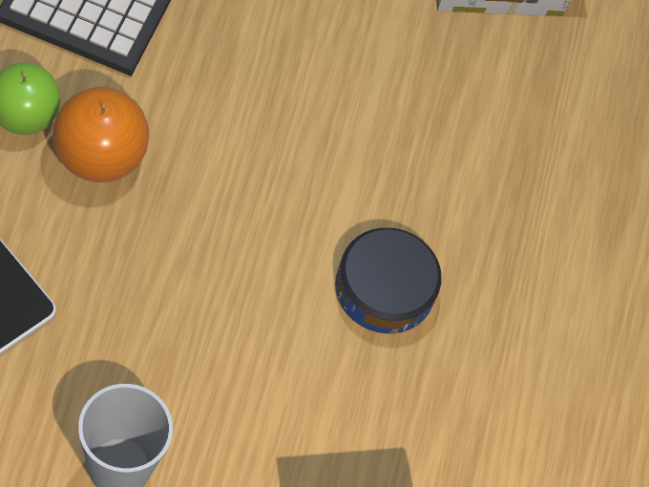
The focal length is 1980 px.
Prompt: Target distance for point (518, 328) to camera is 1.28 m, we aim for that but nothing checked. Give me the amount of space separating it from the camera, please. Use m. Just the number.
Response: 1.67

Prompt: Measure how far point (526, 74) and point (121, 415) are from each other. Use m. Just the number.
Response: 0.51

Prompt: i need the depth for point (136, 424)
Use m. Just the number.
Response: 1.54

